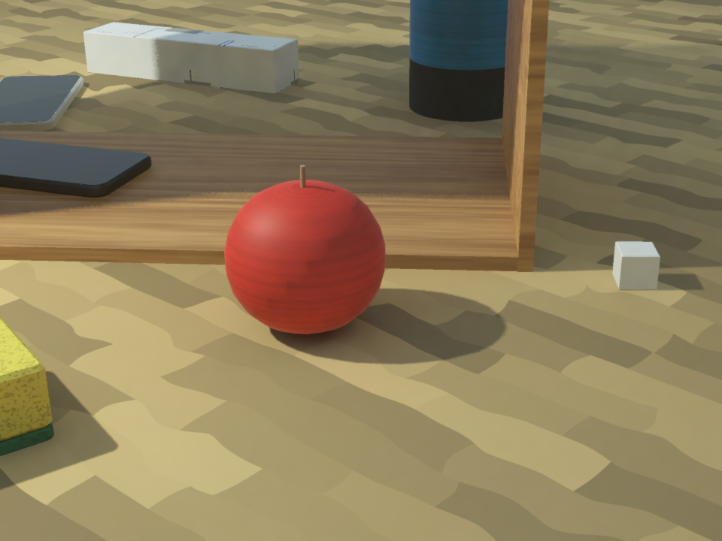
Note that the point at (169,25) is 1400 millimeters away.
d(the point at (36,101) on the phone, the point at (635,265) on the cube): 618 millimeters
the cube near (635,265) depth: 673 millimeters
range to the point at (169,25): 1400 millimeters
